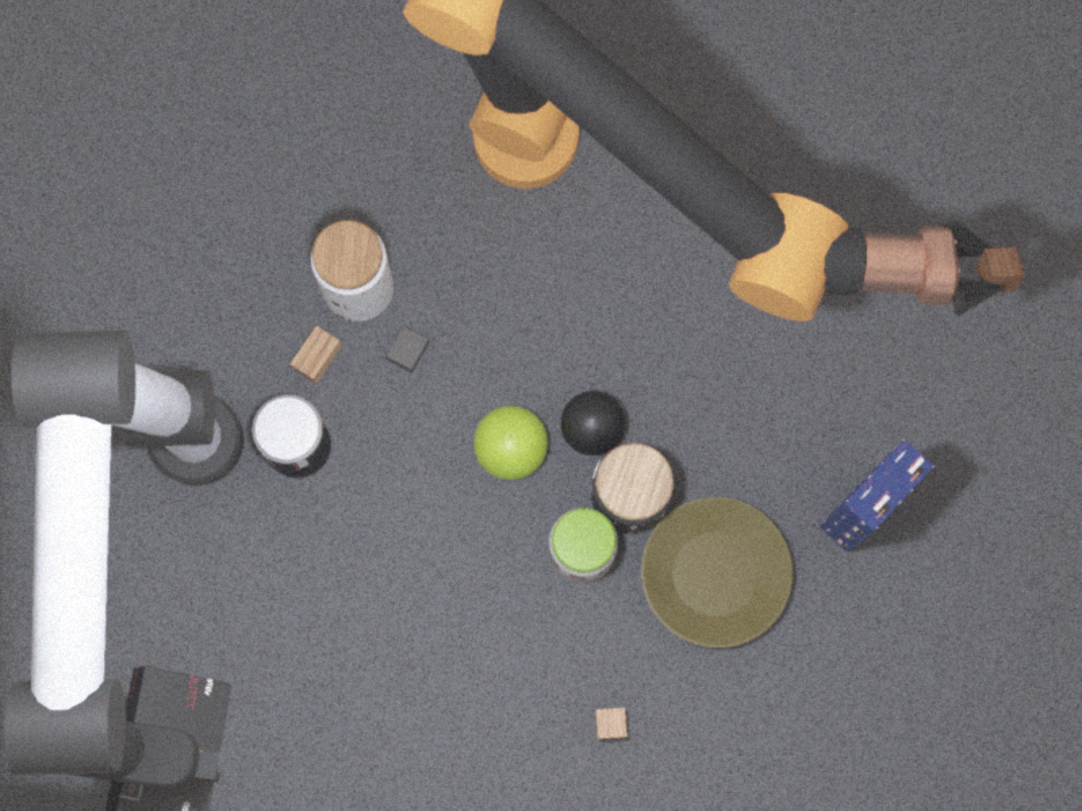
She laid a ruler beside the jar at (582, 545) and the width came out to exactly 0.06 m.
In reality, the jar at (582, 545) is 0.06 m wide.
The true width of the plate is 0.14 m.
